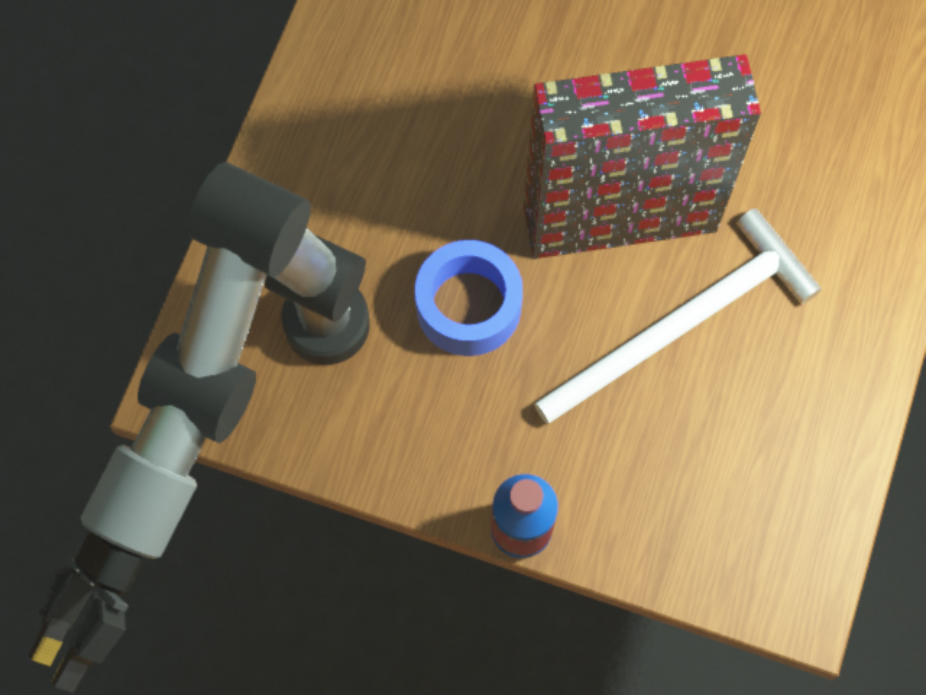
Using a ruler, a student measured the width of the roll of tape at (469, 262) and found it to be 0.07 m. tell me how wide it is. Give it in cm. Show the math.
Real size = 7.0 cm (your figure)
So the width is 7.0 cm.
